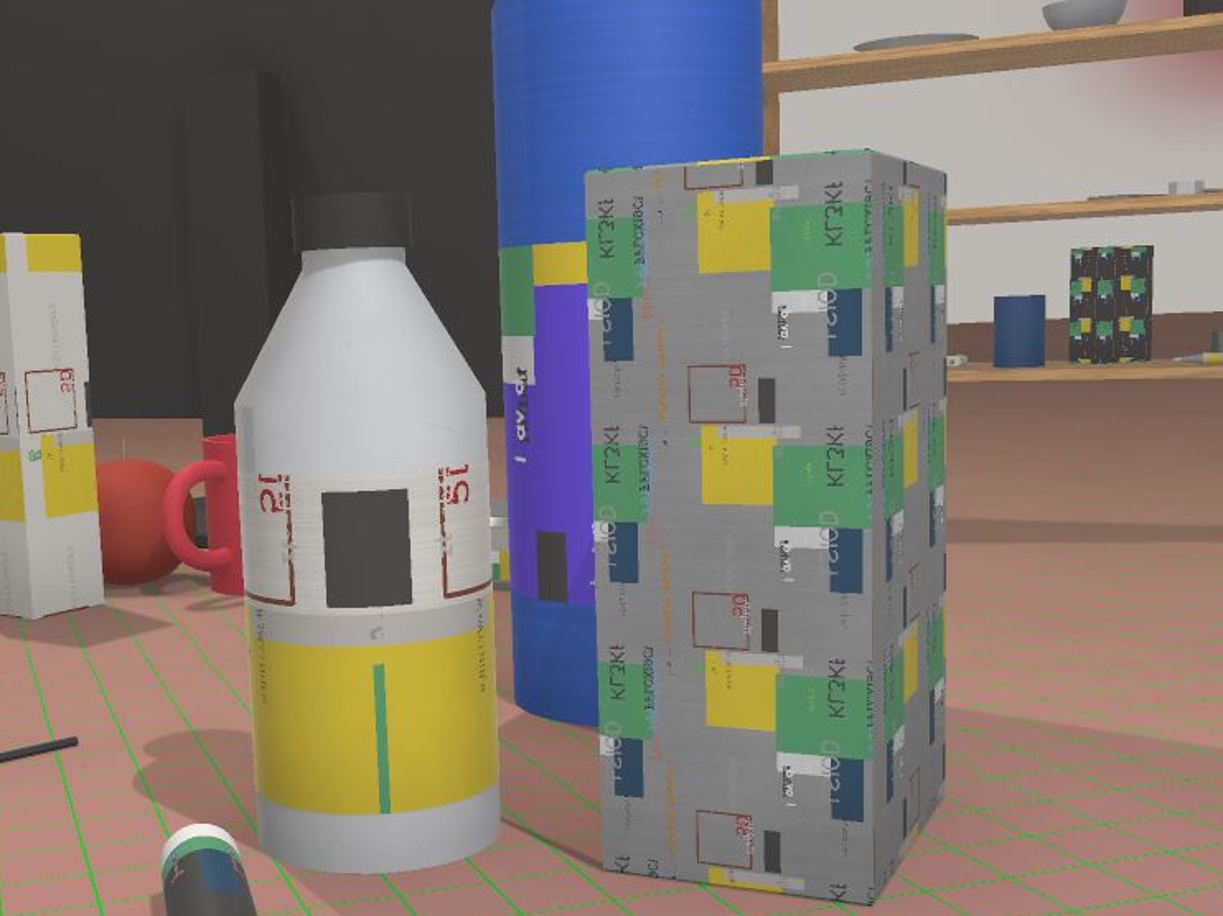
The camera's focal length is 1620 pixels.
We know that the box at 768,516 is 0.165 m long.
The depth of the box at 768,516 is 0.359 m.
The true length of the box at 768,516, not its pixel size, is 0.165 m.
